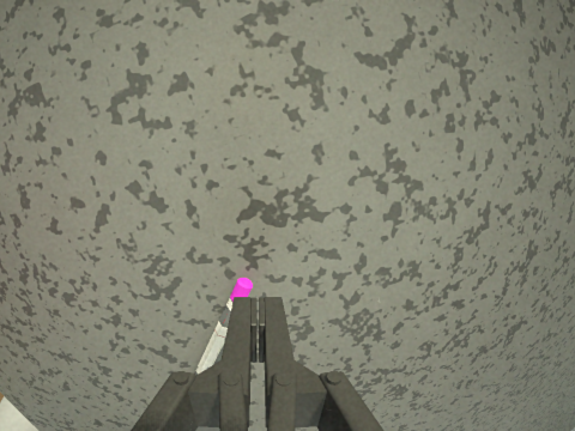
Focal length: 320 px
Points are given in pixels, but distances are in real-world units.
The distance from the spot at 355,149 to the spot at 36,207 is 15.3 centimeters.
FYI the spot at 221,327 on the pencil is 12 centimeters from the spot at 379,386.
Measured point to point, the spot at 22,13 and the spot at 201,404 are 16.5 centimeters apart.
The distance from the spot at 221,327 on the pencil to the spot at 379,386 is 12 centimeters.
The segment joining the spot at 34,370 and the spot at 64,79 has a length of 20 centimeters.
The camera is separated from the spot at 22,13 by 8 centimeters.
